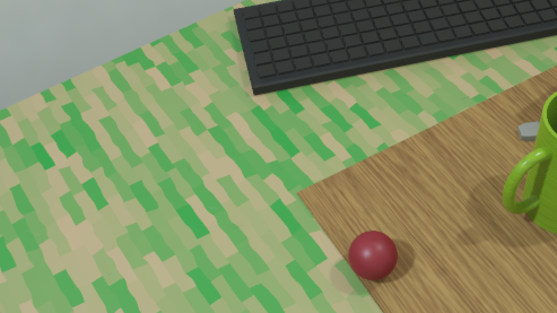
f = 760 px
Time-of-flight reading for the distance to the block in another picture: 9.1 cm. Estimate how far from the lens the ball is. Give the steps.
Physical size ≈ 3.8 cm
Edge pixels: (348, 255), (397, 255)
Apparent size = 397 - 348 = 49 px
Distance = focal length · physical size / apparent size = 760 · 3.8 / 49 = 58.9 cm
